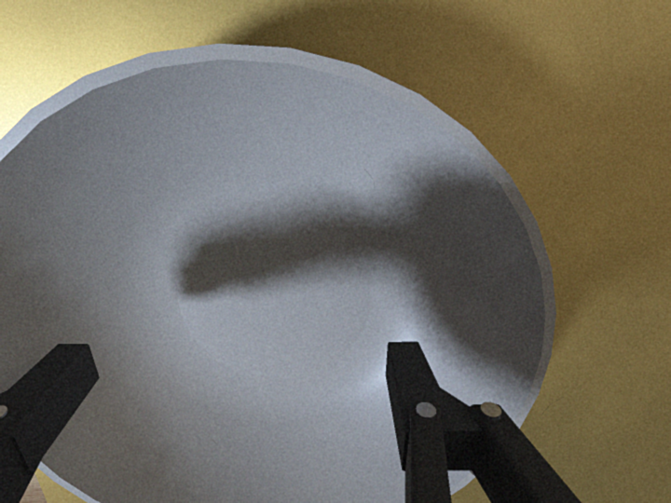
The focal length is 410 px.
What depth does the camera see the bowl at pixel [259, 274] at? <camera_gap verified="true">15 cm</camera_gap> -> 15 cm
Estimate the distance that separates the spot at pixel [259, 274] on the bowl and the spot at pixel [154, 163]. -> 5.2 cm
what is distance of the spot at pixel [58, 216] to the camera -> 11.8 cm
